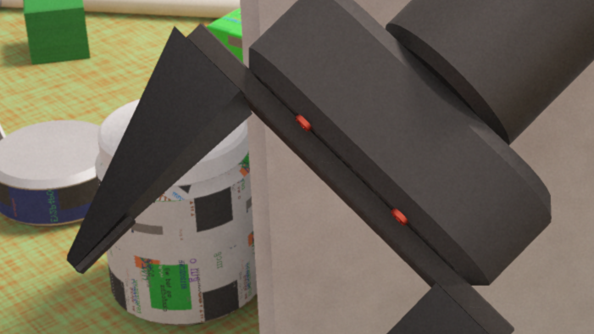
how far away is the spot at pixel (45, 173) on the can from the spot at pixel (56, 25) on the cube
roughly 236 millimetres
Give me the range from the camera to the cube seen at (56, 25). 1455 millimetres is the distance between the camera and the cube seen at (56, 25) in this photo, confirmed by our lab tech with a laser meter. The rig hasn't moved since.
1455 millimetres
